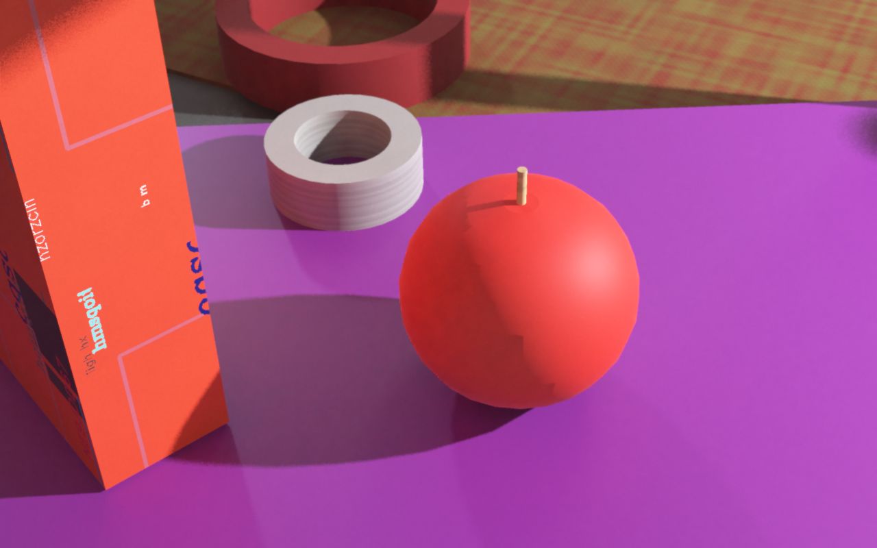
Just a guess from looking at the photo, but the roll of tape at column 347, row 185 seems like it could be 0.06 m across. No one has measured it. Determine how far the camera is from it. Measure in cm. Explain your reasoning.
Actual size ≈ 5.0 cm
Edges: (267, 168), (422, 157)
Apparent size = √((422 − 267)² + (168 − 157)²) = 155 px
Focal length ≈ 1270 px
Depth = focal length × actual size / apparent size = 1270 × 5.0 / 155 = 41.0 cm
